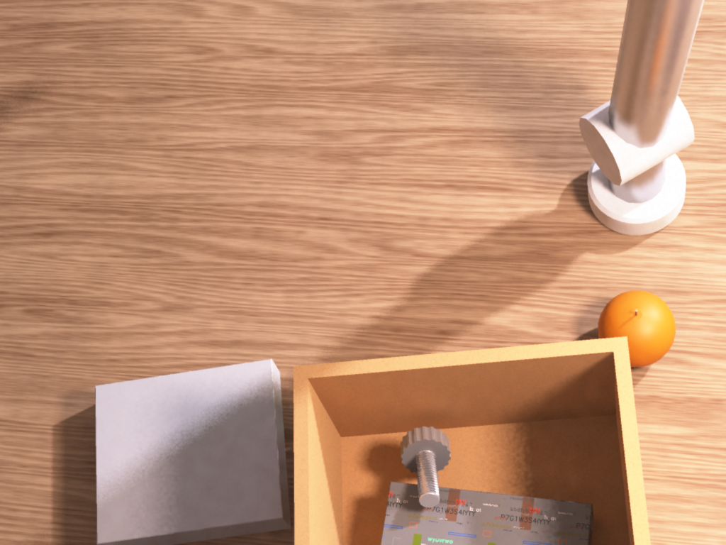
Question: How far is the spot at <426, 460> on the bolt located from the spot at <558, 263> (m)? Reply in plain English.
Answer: The vector from the spot at <426, 460> on the bolt to the spot at <558, 263> has a length of 0.27 m.

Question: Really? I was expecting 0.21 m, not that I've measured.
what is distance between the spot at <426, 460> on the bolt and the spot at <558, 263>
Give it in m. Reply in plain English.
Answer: Straight-line distance, the spot at <426, 460> on the bolt to the spot at <558, 263>: 0.27 m.

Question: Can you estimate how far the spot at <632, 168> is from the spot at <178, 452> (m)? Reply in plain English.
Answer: A straight line from the spot at <178, 452> to the spot at <632, 168> would be 0.52 m long.

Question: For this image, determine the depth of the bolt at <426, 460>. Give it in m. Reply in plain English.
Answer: In camera coordinates, the bolt at <426, 460> has a depth of 1.38 m.

